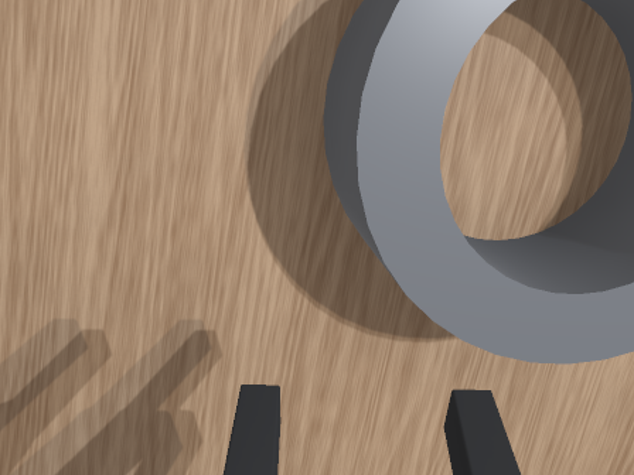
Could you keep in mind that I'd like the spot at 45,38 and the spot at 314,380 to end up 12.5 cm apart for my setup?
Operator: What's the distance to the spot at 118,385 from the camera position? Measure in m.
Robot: Roughly 0.203m.
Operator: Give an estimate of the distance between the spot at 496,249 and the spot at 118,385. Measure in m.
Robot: Roughly 0.125m.
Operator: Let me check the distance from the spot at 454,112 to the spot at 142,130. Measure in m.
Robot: Roughly 0.092m.
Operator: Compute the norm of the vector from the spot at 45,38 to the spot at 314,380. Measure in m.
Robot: Roughly 0.13m.
